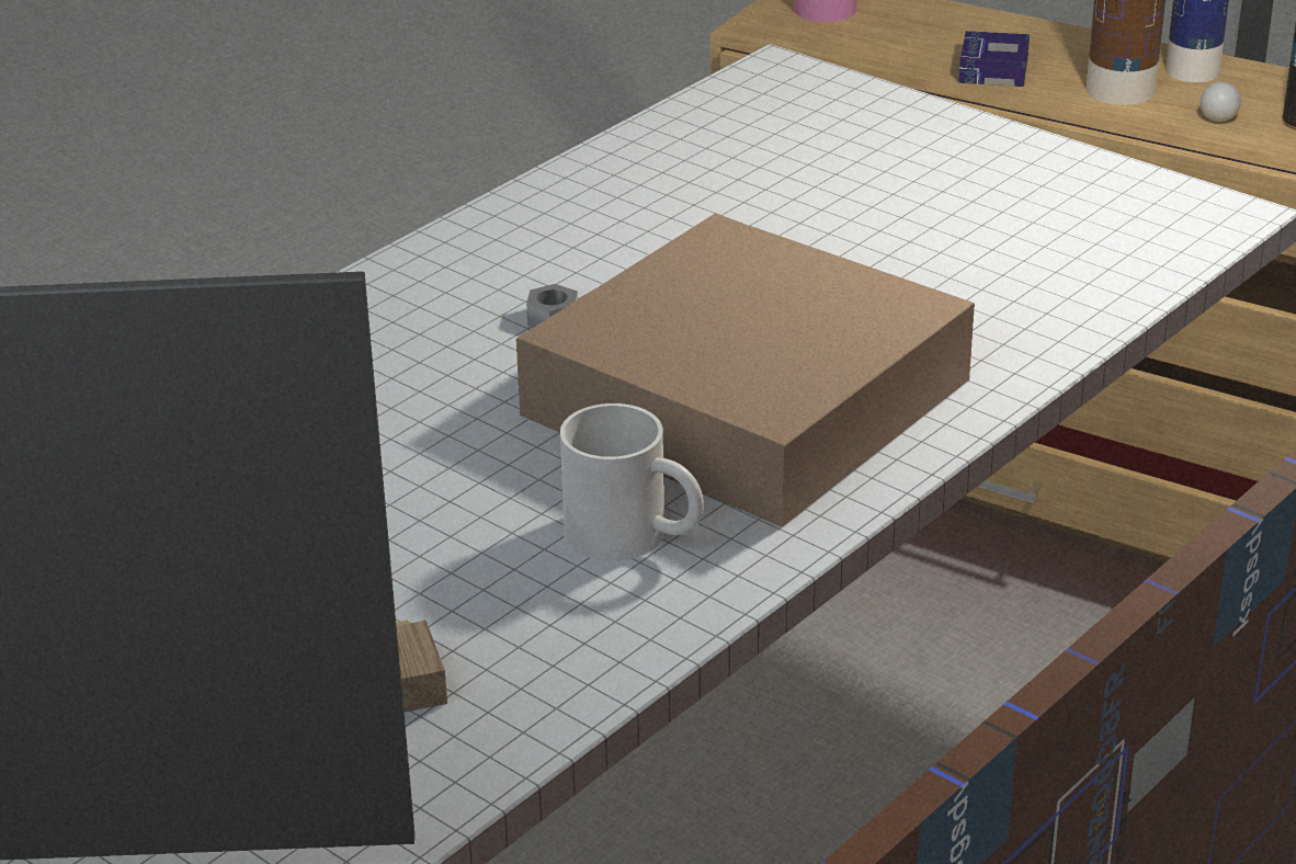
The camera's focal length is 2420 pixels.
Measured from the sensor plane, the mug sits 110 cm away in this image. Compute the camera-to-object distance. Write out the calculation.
Depth ≈ 110.0 cm (as stated)
Answer: 110.0 cm
